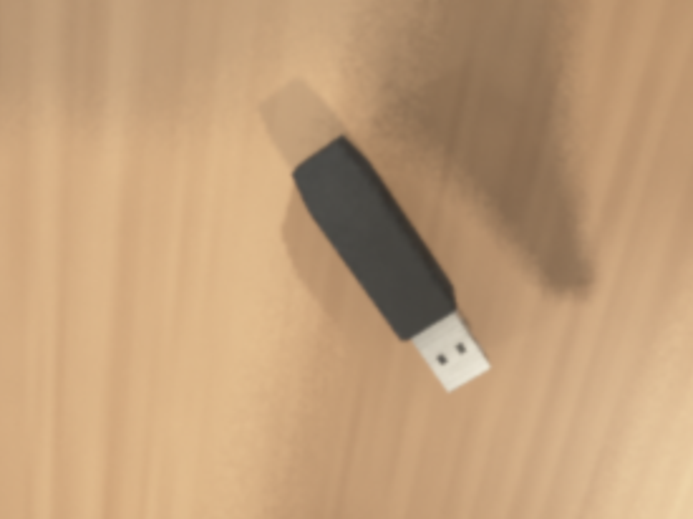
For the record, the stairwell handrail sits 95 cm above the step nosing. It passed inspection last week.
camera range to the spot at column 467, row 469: 14 cm.
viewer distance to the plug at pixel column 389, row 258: 12 cm.
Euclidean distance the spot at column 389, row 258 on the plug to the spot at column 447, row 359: 2 cm.
